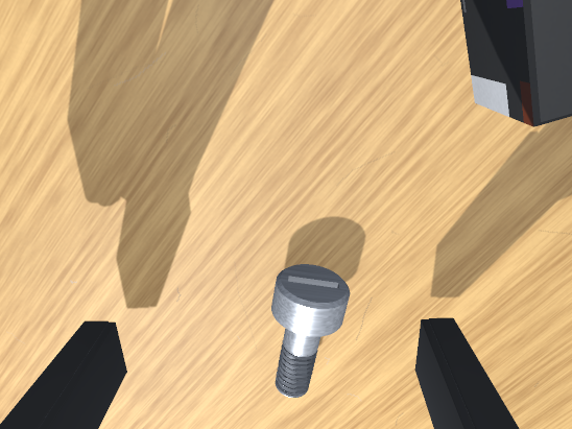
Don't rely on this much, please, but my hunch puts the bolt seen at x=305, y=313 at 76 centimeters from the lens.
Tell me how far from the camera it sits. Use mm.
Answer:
approx. 98 mm
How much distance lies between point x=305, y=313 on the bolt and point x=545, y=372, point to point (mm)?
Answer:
approx. 86 mm
